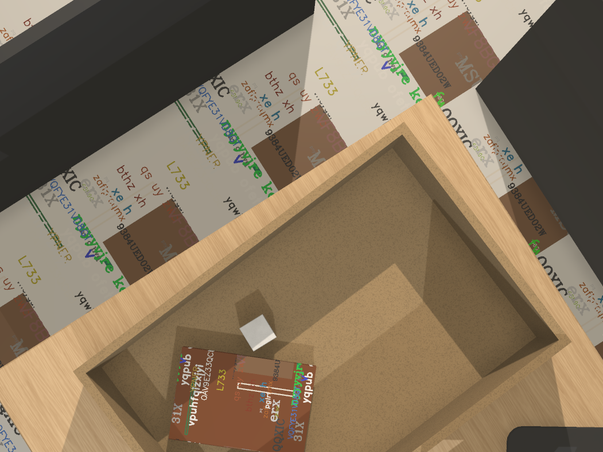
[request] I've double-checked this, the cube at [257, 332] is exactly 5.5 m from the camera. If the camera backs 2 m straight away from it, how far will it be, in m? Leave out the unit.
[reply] 7.5
